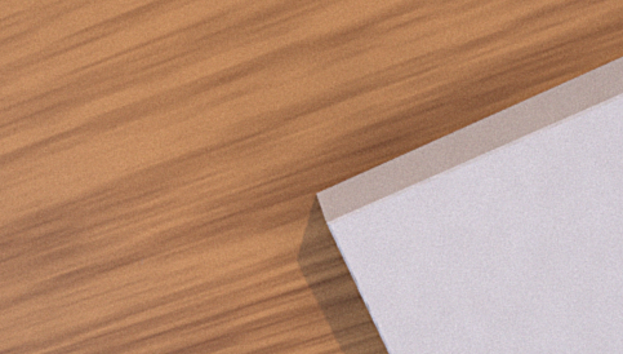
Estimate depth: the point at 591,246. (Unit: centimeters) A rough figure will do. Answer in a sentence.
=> It's about 21 centimetres away.
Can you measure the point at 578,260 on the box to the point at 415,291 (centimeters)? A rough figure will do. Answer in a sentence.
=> It comes to 5 centimetres.
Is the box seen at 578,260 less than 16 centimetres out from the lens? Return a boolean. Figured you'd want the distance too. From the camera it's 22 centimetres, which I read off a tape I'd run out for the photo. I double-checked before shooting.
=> false
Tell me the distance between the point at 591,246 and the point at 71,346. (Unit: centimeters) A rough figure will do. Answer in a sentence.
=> It comes to 18 centimetres.
